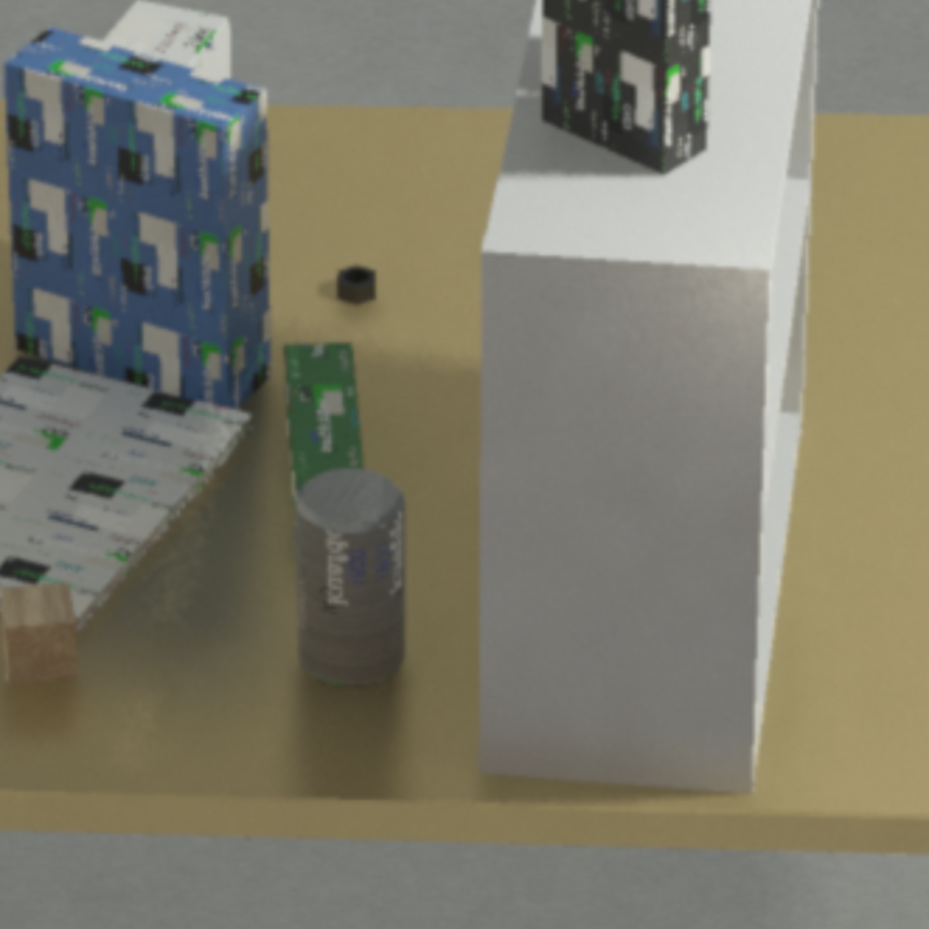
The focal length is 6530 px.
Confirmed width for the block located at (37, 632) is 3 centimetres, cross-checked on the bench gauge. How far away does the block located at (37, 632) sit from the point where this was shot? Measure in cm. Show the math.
Physical size = 3.0 cm (your figure)
Edge pixels: (3, 636), (73, 631)
Size in pixels = √((73 − 3)² + (636 − 631)²) = 70 px
Depth = focal length × physical size / size in pixels = 6530 × 3.0 / 70 = 279.9 cm
